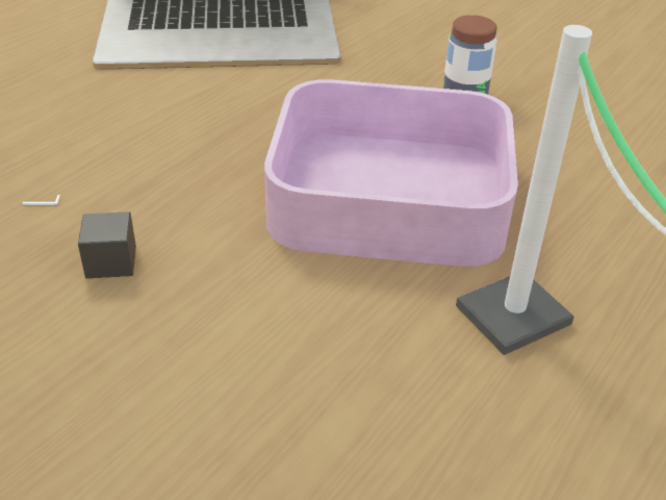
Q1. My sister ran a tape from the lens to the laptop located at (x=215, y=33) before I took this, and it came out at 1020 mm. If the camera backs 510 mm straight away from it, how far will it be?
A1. 1530 mm.

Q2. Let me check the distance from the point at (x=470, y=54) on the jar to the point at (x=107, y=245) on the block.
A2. Roughly 430 mm.

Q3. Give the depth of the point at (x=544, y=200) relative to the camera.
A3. Roughly 594 mm.

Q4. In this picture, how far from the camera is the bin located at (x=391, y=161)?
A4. Roughly 836 mm.

